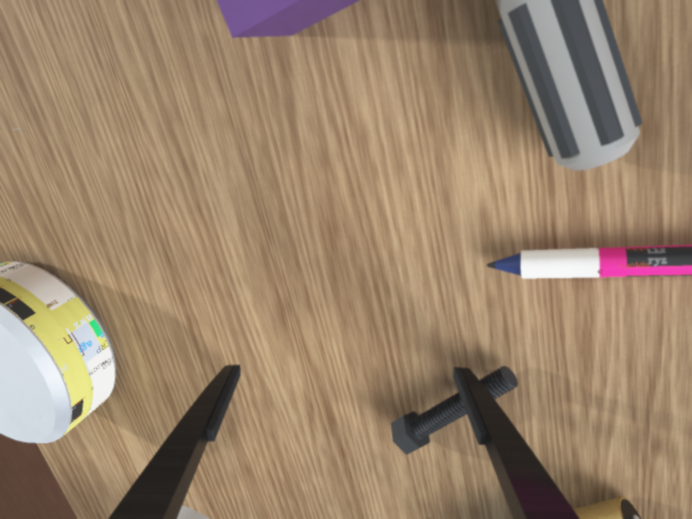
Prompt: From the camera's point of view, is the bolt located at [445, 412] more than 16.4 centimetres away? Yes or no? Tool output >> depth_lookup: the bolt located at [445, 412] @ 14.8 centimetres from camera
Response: no

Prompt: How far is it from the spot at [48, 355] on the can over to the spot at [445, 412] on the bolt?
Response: 14.1 centimetres

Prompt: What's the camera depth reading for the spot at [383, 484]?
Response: 18.2 centimetres

